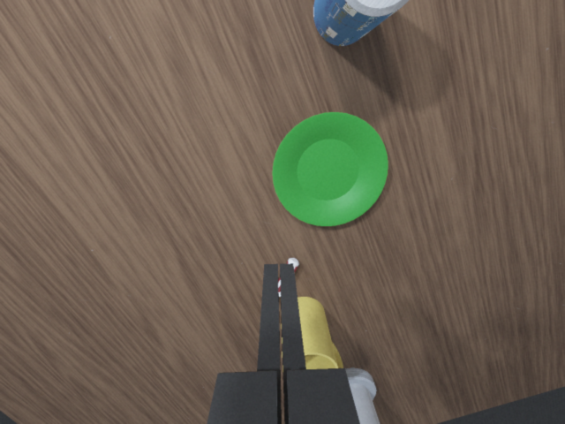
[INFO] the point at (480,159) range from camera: 36.8cm.
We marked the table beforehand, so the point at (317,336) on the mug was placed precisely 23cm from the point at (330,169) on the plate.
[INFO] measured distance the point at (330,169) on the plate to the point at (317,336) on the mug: 23cm.
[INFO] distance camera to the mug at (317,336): 37.5cm.
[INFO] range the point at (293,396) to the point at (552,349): 69.6cm.
